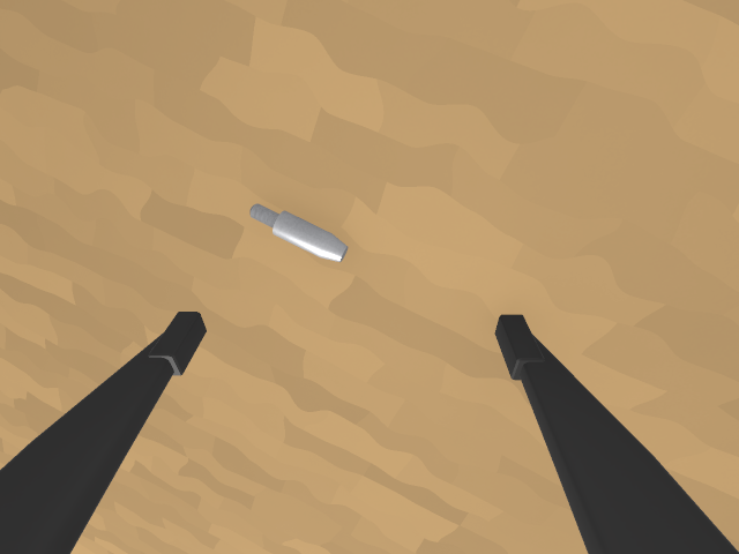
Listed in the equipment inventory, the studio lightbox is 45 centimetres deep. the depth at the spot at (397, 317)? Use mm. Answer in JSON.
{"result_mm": 134}

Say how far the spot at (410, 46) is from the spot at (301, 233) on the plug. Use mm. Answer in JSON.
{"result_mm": 64}

